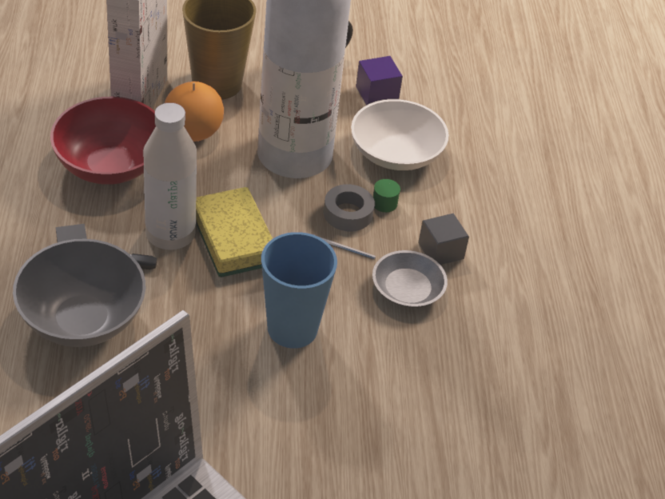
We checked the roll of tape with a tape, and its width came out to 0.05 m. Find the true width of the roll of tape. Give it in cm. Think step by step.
True span ≈ 5.0 cm (given)
No estimate is needed, so the answer is 5.0 cm.
